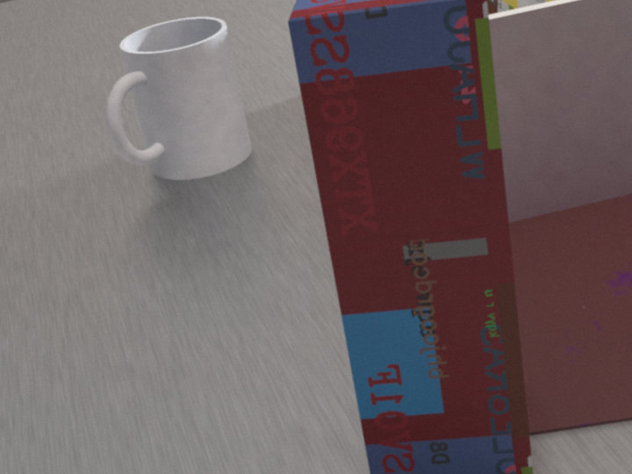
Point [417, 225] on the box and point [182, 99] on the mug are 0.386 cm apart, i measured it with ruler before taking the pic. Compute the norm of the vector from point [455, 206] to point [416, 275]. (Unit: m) approximately 0.031 m
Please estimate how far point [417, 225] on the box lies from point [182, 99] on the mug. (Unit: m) It looks closer to 0.386 m, so I'd double-check that 0.386 cm.
